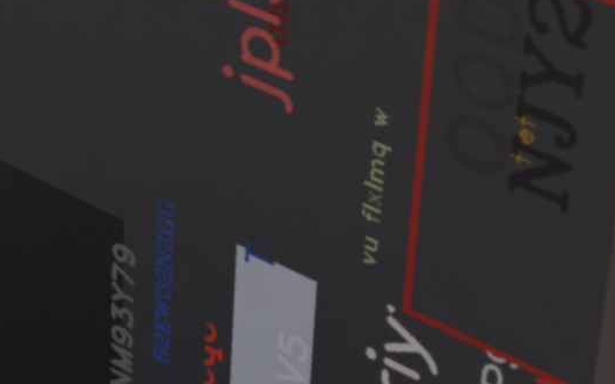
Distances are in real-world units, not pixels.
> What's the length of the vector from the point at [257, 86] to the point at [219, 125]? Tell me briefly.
roughly 1 centimetre
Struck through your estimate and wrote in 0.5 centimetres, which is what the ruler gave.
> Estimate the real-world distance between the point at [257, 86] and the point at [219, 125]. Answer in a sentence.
No need to estimate: it's 0.5 centimetres.
